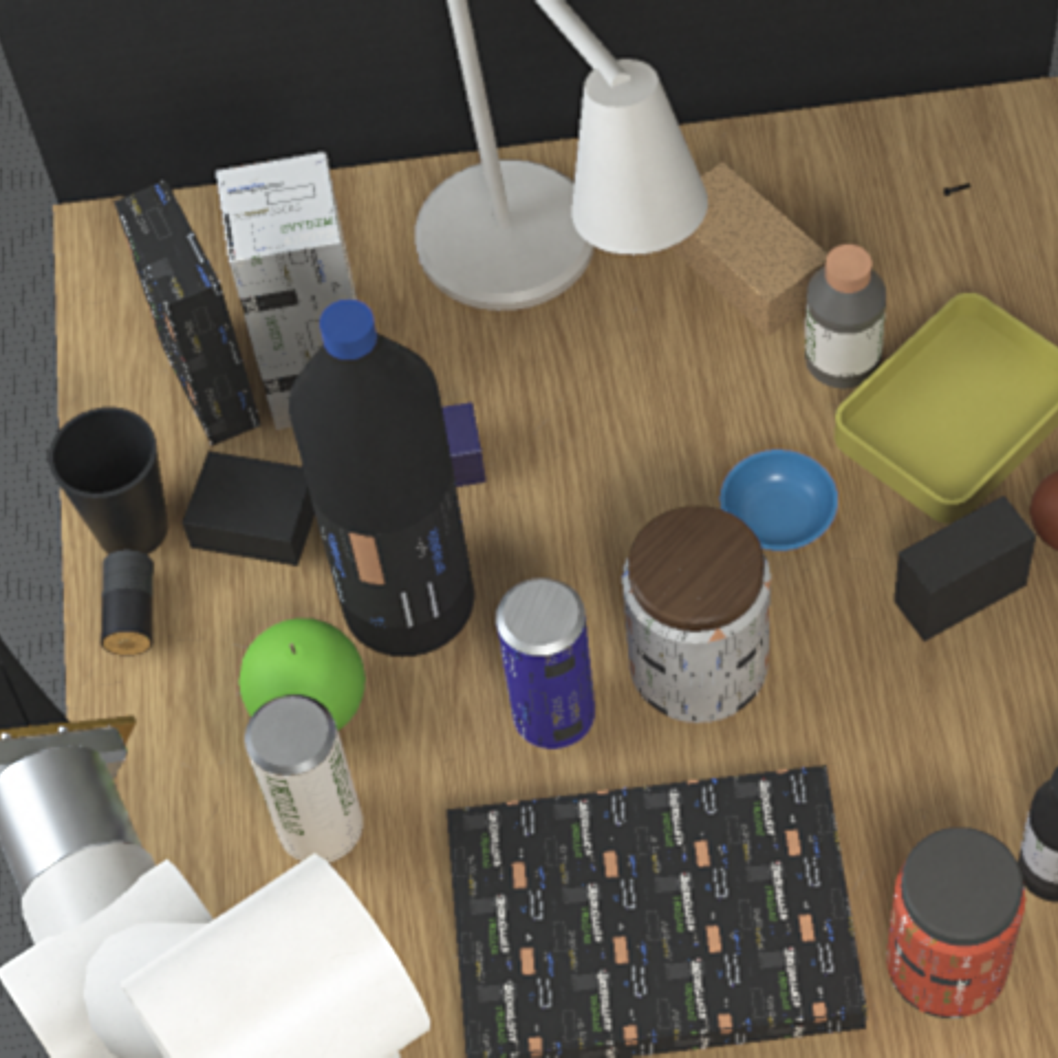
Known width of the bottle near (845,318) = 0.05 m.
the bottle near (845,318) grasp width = 0.05 m
